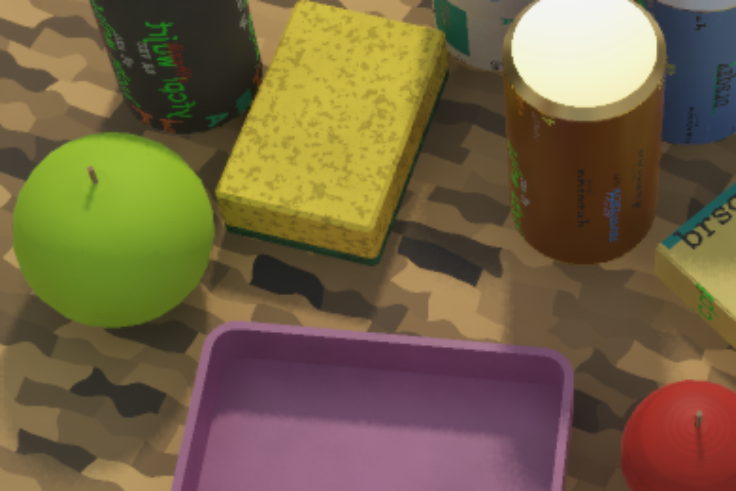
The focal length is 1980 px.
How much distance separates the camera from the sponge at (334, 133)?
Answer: 87.4 cm
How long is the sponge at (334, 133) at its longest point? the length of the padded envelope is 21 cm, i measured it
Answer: 11.5 cm
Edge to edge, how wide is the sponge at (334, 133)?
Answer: 7.5 cm
